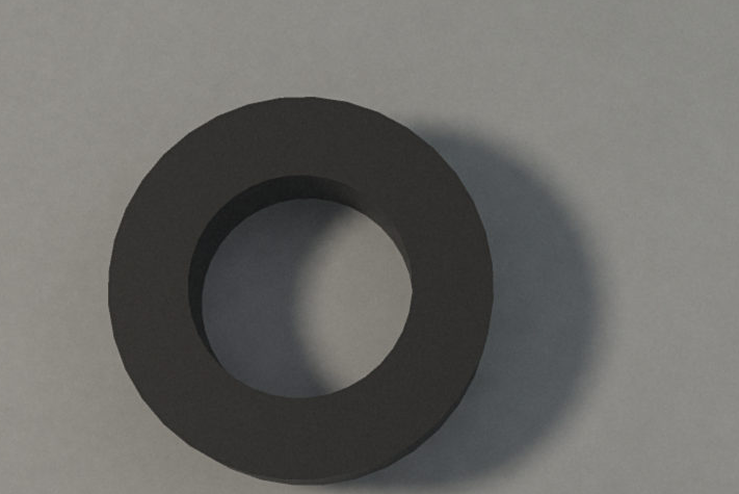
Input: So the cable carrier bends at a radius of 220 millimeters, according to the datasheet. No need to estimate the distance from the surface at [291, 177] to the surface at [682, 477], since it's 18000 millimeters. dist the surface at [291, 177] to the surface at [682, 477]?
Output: 18000 millimeters can't be right. It looks like about 73 millimeters.
